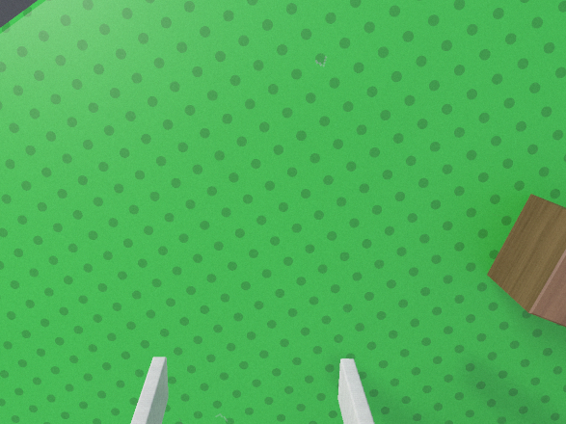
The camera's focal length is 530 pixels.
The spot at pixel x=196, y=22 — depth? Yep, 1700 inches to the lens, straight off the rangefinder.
About 6.2 inches, going by the photo. Is 1700 inches a typo?
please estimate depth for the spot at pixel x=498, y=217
About 7 inches
